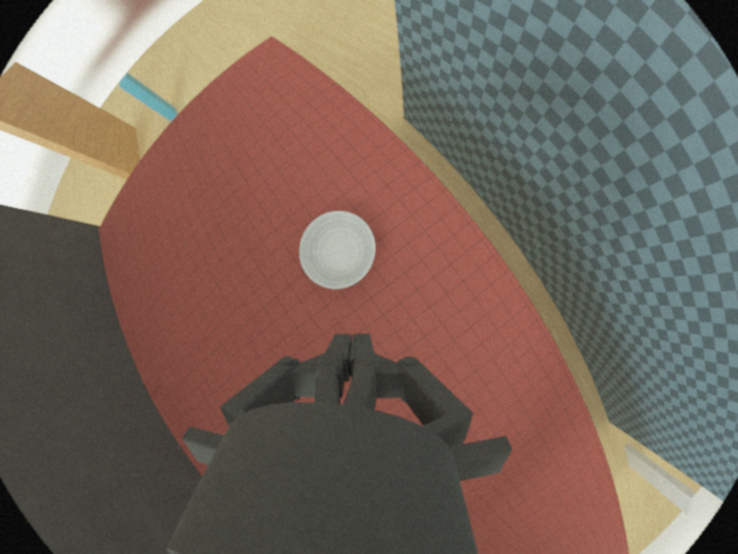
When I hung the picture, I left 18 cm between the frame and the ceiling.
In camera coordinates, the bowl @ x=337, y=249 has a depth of 32 cm.
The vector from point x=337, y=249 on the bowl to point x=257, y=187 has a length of 16 cm.
